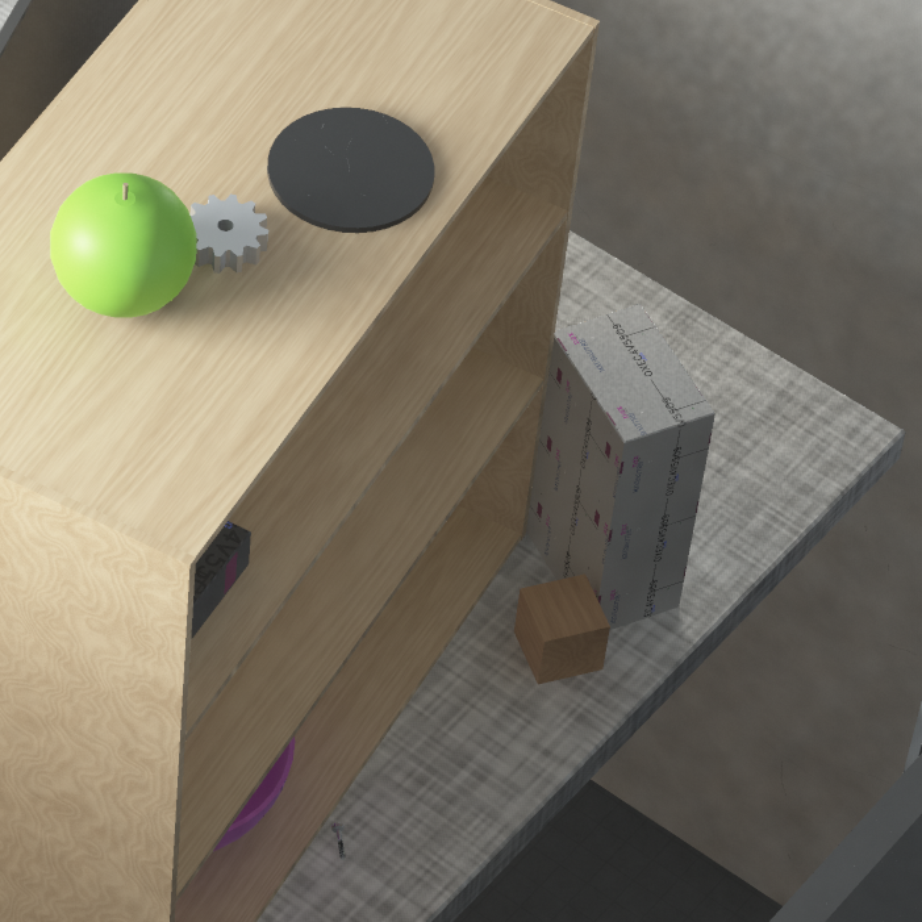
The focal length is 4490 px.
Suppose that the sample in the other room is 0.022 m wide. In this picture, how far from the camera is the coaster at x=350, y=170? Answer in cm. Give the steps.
True size ≈ 8.6 cm
Endpoints: (267, 170), (433, 170)
Size in pixels = 433 − 267 = 166 px
Distance = focal length × true size / size in pixels = 4490 × 8.6 / 166 = 232.6 cm
